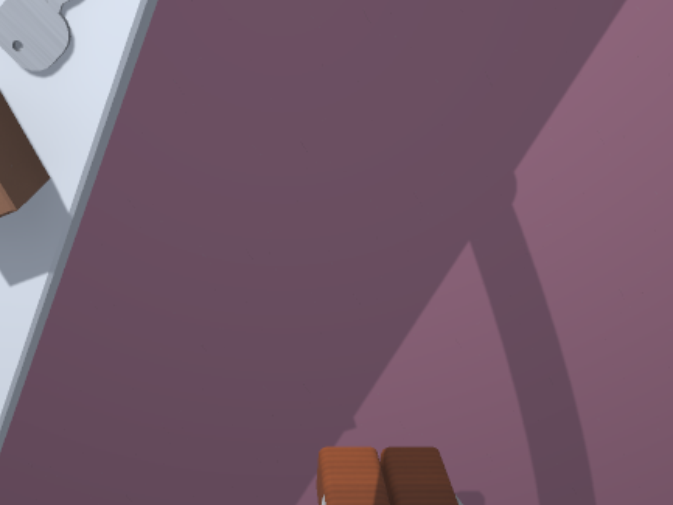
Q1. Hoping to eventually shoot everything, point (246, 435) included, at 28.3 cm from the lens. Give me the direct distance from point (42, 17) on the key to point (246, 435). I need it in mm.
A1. approximately 1372 mm

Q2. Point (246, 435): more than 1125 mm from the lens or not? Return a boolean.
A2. true

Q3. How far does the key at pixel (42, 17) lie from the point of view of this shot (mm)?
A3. approximately 230 mm

